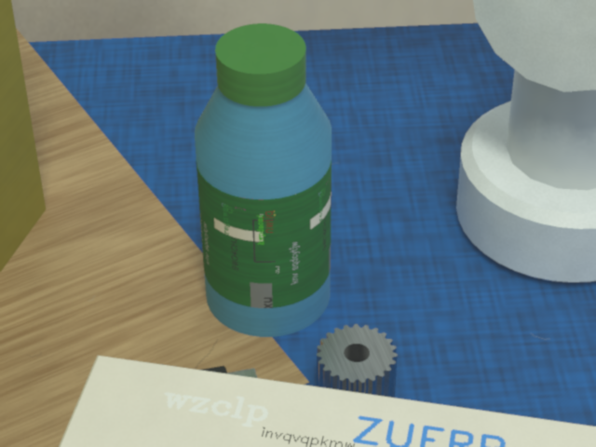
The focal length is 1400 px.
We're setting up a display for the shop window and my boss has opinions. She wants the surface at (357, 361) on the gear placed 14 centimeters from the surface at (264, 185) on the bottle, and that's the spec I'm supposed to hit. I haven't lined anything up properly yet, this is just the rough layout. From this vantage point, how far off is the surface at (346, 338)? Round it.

49 centimeters

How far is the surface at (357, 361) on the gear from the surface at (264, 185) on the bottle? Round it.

7 centimeters

